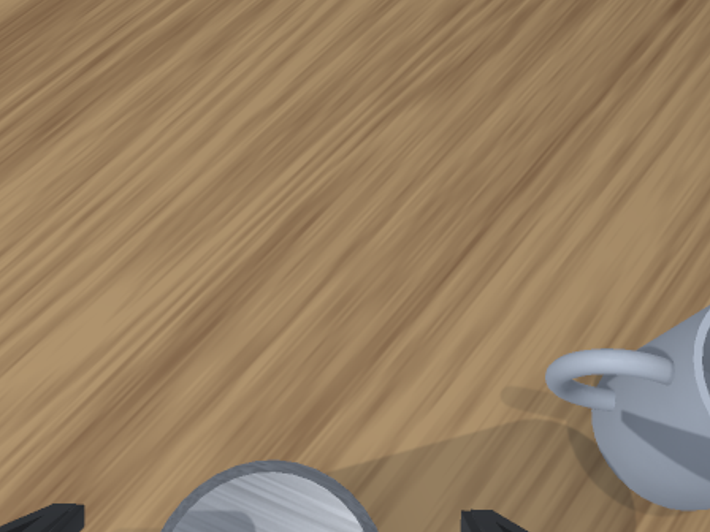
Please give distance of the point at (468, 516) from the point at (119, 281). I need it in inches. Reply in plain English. Estimated: 10.4 in.
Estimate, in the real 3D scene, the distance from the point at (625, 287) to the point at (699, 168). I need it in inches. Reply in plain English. 3.7 in
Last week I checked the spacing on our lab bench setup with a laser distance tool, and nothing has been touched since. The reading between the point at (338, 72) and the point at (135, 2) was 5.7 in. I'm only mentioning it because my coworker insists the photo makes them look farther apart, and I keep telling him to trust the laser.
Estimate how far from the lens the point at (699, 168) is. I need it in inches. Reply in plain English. The camera is 14.7 in from the point at (699, 168).
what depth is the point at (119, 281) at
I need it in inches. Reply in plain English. Depth: 13.1 in.
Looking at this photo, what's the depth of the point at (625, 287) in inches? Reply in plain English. That's 13.5 in.
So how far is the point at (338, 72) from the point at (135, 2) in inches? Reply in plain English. It comes to 5.7 in.
